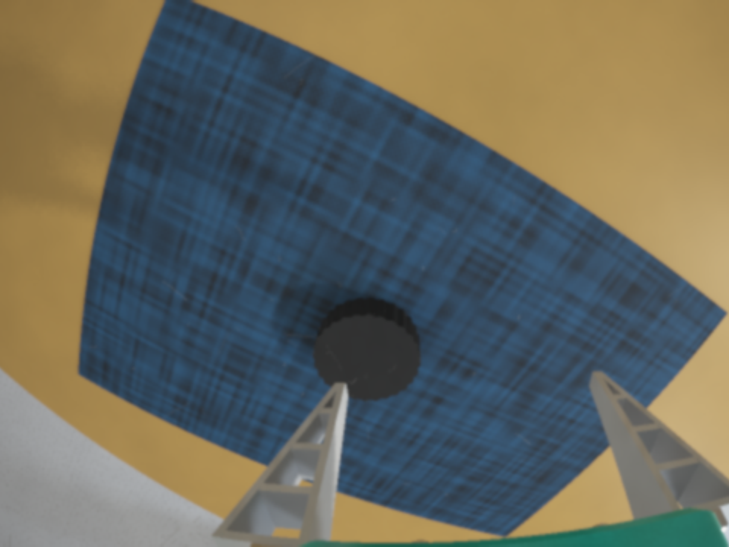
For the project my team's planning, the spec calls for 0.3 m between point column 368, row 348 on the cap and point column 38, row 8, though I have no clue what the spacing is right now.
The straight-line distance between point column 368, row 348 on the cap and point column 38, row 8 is 0.238 m.
